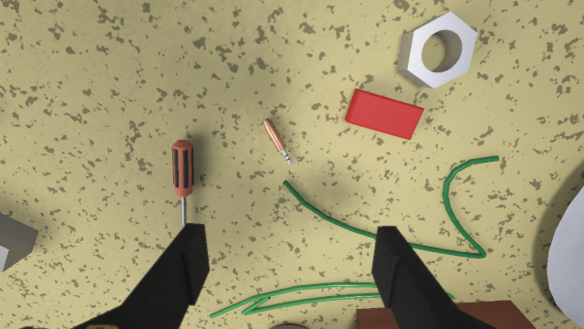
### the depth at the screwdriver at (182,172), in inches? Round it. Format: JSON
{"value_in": 8}

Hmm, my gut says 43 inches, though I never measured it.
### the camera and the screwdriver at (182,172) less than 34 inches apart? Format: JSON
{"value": true}

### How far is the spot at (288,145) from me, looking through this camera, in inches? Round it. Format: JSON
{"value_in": 8}

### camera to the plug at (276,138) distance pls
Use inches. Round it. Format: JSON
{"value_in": 8}

